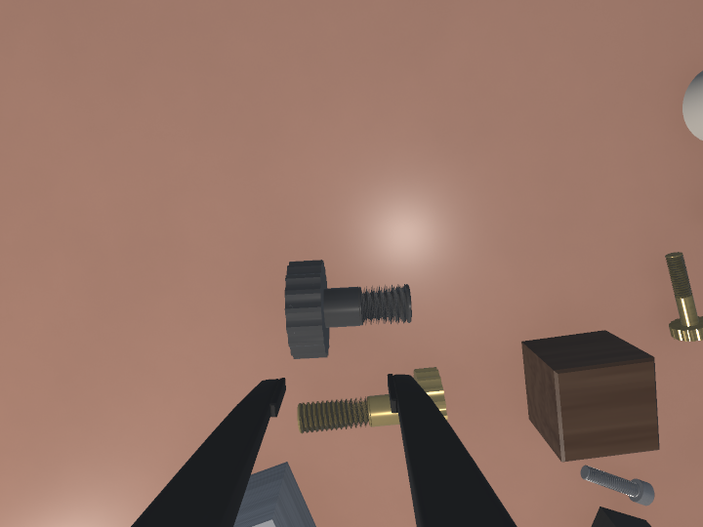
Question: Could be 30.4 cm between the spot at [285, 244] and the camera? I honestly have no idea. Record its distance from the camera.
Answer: 25.4 cm or so.

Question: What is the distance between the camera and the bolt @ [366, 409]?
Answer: Looks like 24.2 cm.

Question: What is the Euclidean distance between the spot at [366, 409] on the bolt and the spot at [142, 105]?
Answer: Roughly 19.4 cm in a straight line.

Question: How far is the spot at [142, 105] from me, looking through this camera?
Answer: It's about 24.5 cm away.

